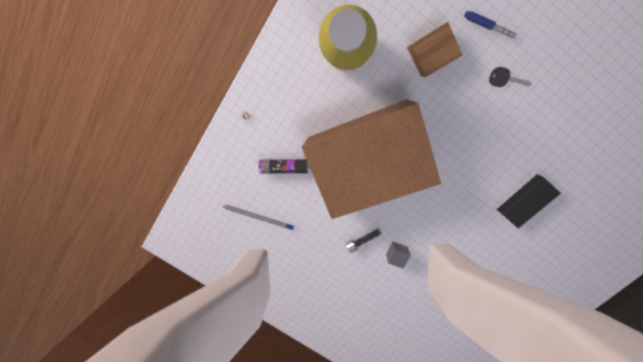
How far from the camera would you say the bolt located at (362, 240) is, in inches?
18.2 in
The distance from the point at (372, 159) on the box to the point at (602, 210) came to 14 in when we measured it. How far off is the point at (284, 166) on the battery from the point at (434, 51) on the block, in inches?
9.4 in
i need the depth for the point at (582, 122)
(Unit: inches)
15.7 in
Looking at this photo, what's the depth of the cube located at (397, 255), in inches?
17.8 in
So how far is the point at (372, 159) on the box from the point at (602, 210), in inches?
14 in
